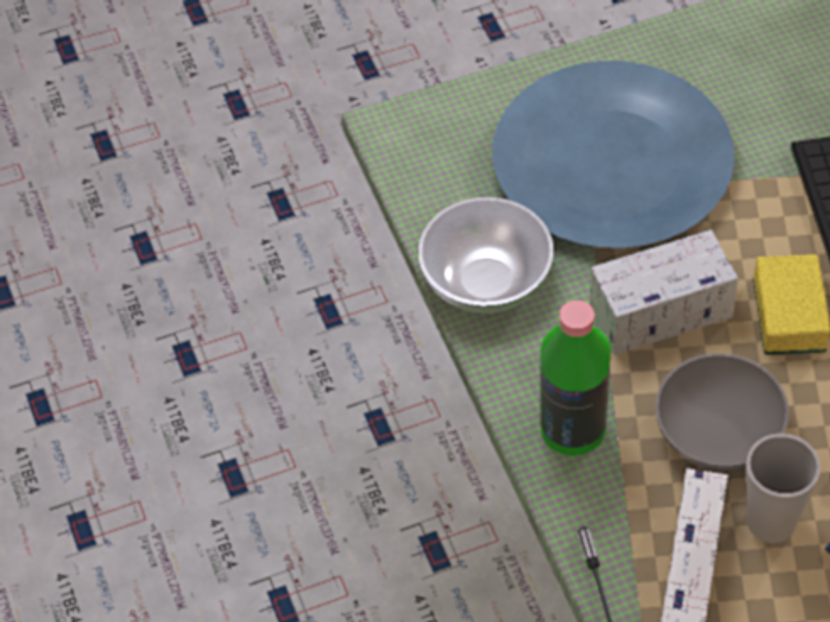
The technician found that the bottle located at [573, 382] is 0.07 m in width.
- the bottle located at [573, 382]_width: 0.07 m
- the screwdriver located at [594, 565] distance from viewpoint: 2.04 m
